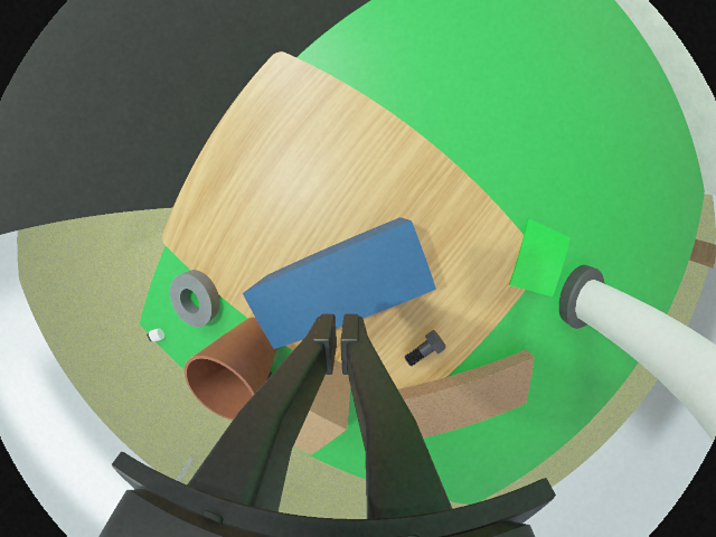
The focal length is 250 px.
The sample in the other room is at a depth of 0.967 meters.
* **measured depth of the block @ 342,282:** 0.19 meters
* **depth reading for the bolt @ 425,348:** 0.25 meters
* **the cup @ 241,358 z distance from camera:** 0.183 meters
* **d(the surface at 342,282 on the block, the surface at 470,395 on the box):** 0.229 meters
